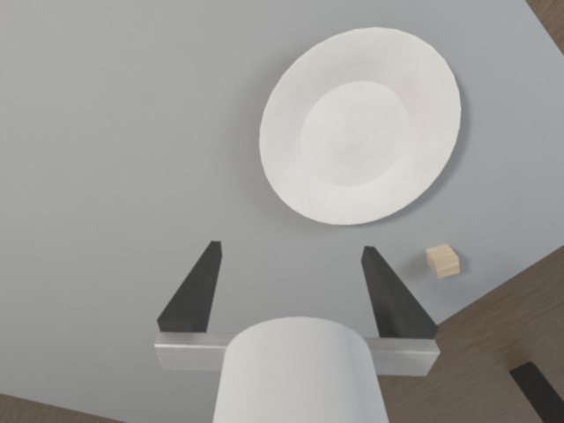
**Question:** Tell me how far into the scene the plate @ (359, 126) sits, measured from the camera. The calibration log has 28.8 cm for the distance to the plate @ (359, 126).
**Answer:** 28.8 cm

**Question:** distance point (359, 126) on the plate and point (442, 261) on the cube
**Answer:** 20.8 cm

